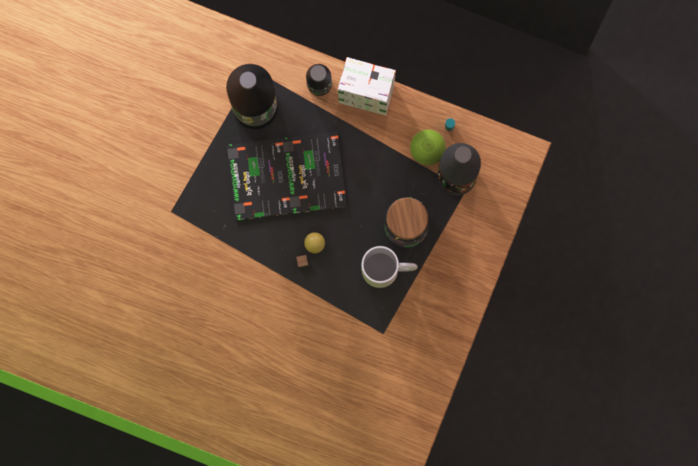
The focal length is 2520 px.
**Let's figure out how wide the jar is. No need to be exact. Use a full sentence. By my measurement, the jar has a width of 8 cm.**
The true width of the jar is 8 cm.

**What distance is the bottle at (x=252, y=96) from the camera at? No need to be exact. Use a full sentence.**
The depth of the bottle at (x=252, y=96) is 443 cm.

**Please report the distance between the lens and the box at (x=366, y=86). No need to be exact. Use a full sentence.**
The box at (x=366, y=86) sits 454 cm from the camera.

